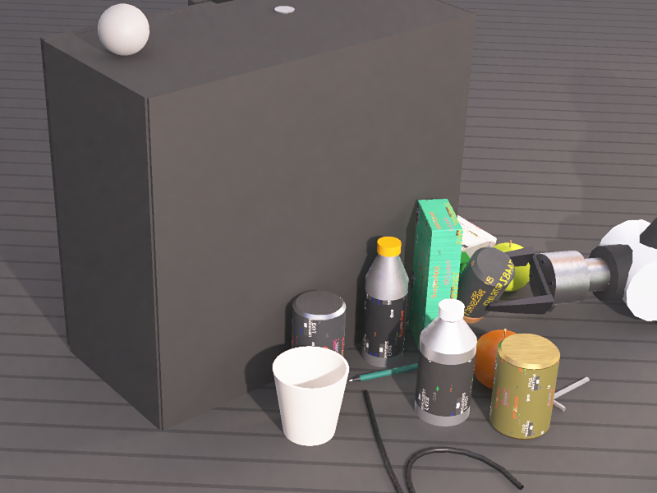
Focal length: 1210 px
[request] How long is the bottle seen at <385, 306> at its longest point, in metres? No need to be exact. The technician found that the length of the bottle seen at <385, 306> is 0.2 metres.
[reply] Along its longest axis, the bottle seen at <385, 306> measures 0.2 metres.
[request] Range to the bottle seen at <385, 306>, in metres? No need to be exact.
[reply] In camera coordinates, the bottle seen at <385, 306> has a depth of 1.7 metres.
